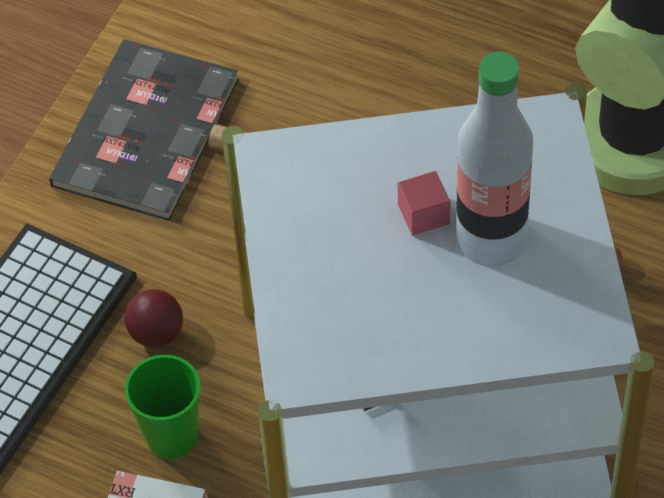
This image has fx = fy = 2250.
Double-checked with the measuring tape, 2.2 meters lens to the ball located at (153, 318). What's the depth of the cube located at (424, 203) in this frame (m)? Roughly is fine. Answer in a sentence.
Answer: Measured from the camera, the cube located at (424, 203) is 1.9 meters away.
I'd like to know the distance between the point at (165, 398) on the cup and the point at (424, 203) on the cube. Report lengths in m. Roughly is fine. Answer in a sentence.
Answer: The distance from the point at (165, 398) on the cup to the point at (424, 203) on the cube is 0.4 meters.
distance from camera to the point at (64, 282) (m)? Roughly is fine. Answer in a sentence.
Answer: Along the camera's viewing axis, the point at (64, 282) is 2.3 meters out.
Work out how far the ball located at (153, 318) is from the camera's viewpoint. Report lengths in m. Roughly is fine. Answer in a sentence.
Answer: The depth of the ball located at (153, 318) is 2.2 meters.
